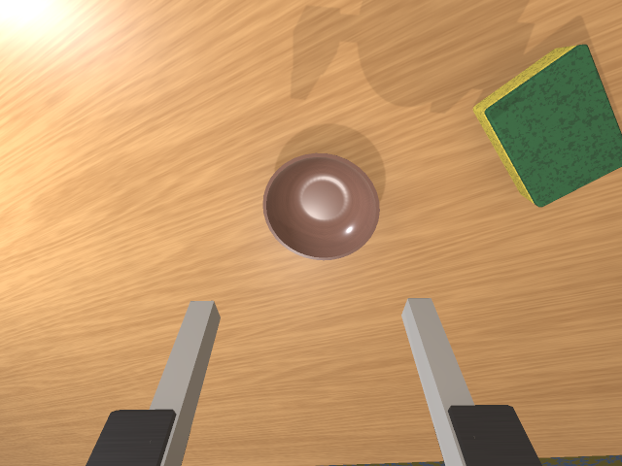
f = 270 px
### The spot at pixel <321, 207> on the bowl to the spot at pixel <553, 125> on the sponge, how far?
17.5cm

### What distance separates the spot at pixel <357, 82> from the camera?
20.7cm

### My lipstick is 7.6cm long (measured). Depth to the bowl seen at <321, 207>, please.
25.7cm

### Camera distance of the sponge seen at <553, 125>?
18.1cm

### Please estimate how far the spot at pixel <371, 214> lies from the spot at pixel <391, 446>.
44cm

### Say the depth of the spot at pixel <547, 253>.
25.5cm

